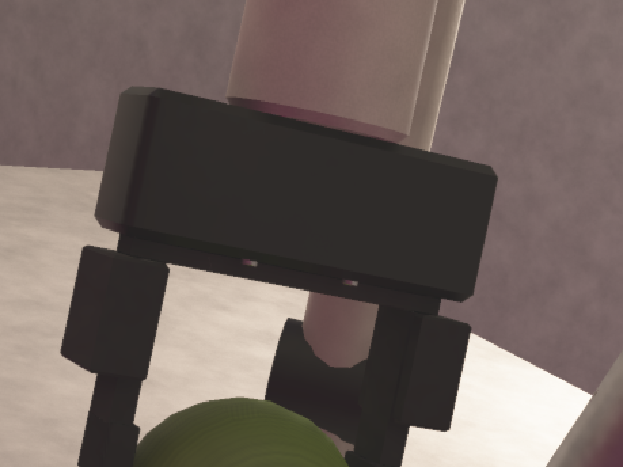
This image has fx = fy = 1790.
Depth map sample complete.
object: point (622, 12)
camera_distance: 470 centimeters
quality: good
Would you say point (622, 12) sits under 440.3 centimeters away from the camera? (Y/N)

N

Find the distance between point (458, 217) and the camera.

about 67.2 centimeters

